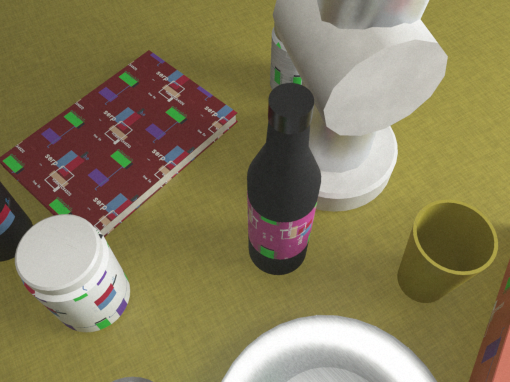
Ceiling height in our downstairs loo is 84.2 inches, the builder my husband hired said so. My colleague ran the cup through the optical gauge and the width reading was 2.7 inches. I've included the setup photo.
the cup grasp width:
2.7 inches.
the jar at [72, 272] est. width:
2.8 inches.
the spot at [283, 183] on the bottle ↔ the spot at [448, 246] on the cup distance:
8.2 inches.
